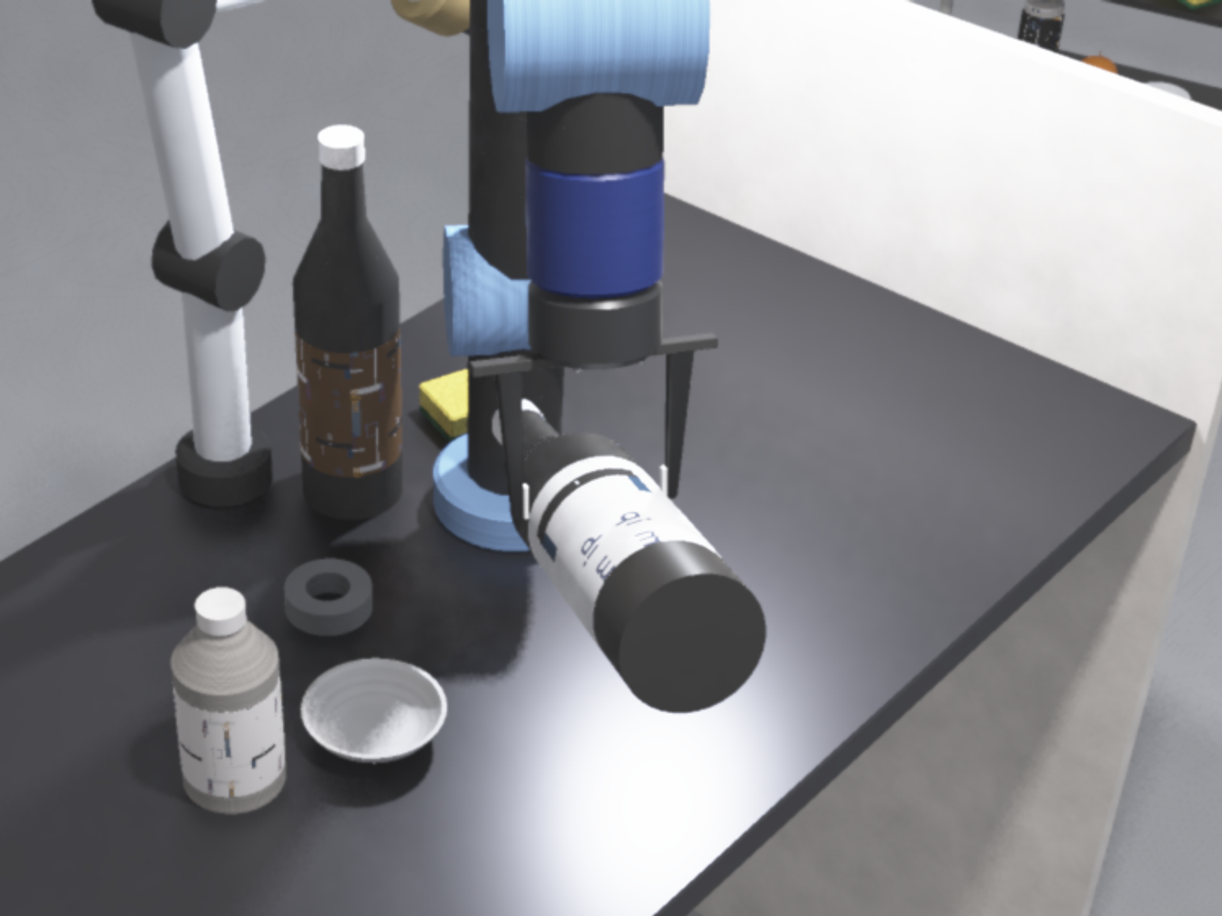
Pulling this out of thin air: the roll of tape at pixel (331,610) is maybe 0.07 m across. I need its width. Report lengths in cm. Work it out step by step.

Distance from the camera ≈ 156.7 cm
Endpoints: (285, 597), (372, 597)
Apparent size = 372 − 285 = 87 px
Focal length ≈ 2230 px
Actual size = distance from the camera × apparent size ÷ focal length = 156.7 × 87 ÷ 2230 = 6.1 cm
